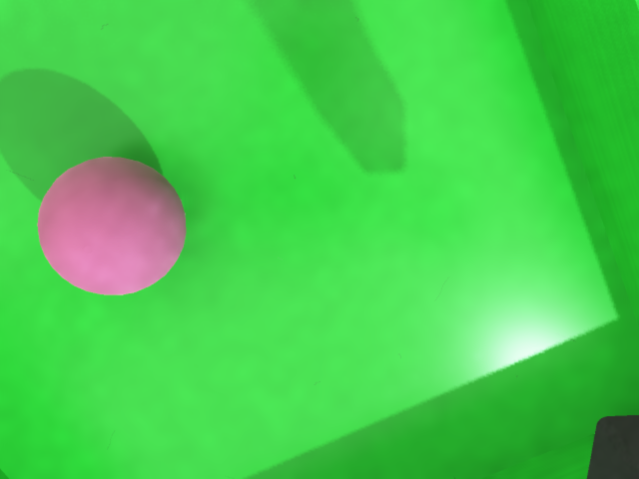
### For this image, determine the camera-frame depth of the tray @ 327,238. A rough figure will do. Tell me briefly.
About 0.14 meters from the camera.

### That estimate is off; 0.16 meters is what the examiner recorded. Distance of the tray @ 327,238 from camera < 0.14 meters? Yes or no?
No

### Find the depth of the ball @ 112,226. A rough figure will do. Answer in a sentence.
That's 0.12 meters.

